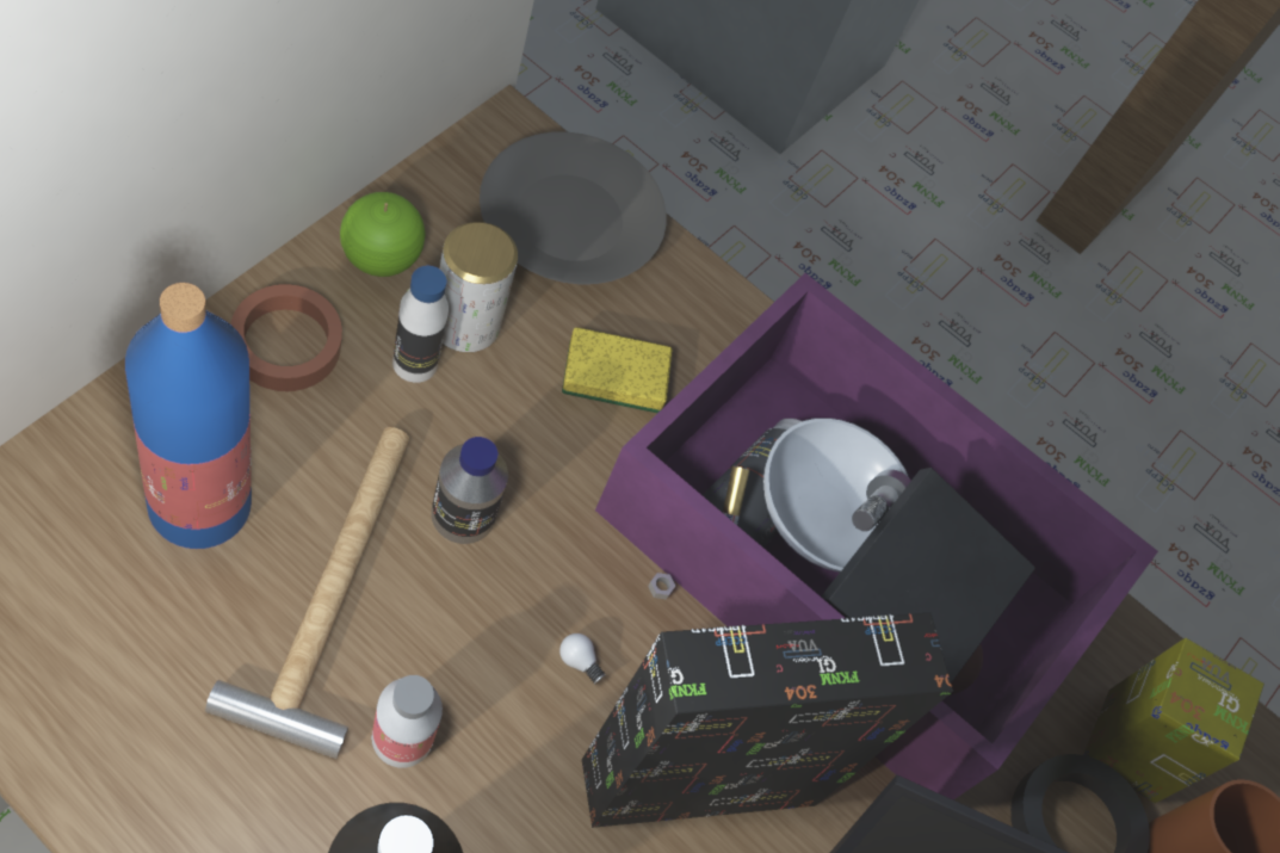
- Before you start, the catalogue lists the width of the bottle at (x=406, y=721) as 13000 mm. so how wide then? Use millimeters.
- Roughly 47 mm. The 13000 mm figure must have the wrong number or unit.
